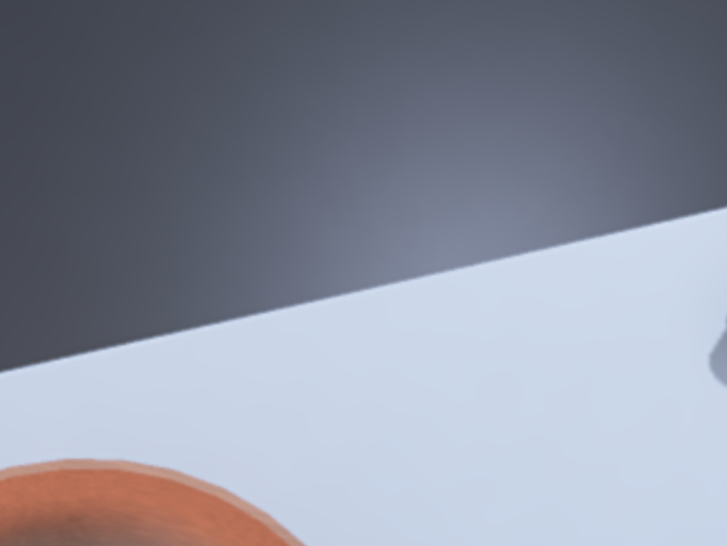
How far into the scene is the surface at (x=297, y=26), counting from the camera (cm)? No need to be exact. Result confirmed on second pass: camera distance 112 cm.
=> 112 cm
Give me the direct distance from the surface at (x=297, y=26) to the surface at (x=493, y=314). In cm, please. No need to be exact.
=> 83 cm
